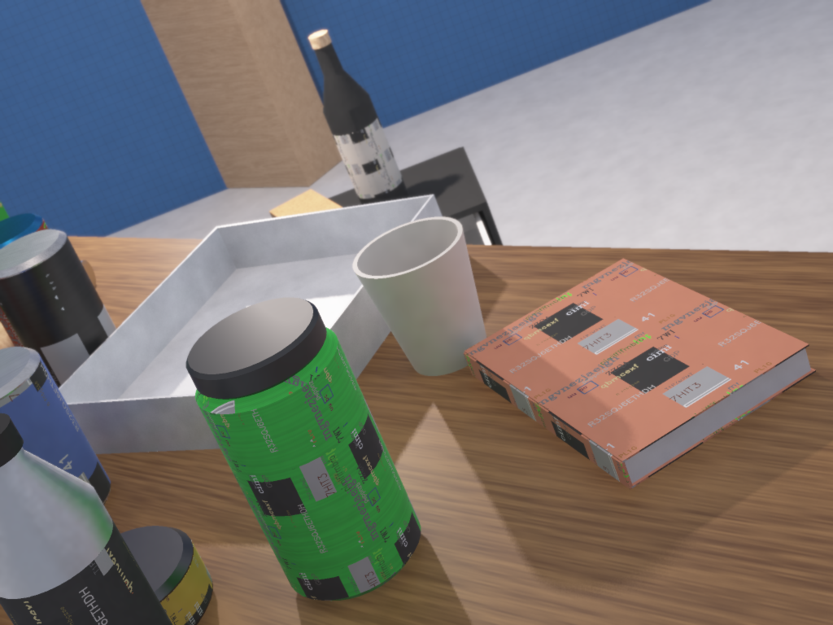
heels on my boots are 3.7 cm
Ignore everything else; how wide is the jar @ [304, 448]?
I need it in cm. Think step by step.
Depth ≈ 69.2 cm
Opposite edges: (239, 483), (372, 417)
Span in the image = √((372 − 239)² + (483 − 417)²) = 148 px
Focal length ≈ 1380 px
True span = depth × span in the image ÷ focal length = 69.2 × 148 ÷ 1380 = 7.4 cm
